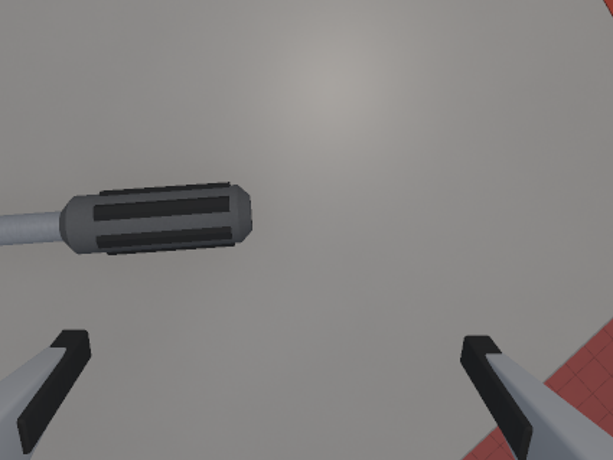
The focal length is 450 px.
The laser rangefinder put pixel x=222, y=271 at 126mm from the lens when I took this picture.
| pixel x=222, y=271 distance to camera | 126mm |
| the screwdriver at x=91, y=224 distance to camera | 106mm |
